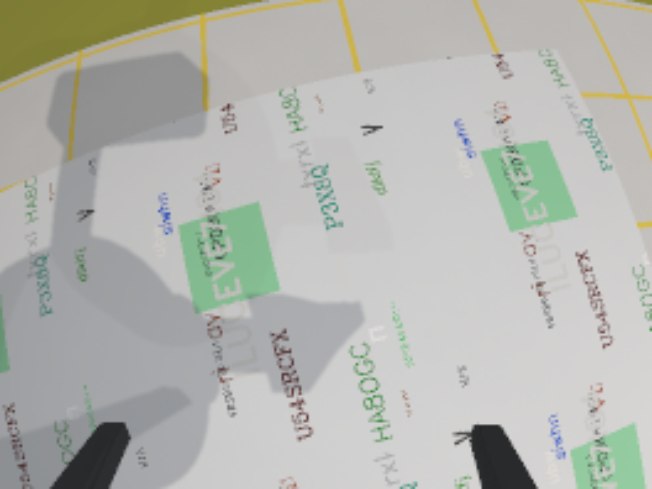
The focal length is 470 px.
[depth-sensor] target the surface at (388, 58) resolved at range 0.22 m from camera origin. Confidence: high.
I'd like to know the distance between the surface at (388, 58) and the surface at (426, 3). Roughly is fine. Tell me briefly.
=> The Euclidean distance from the surface at (388, 58) to the surface at (426, 3) measures 0.05 m.
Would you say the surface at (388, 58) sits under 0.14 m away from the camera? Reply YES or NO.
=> NO
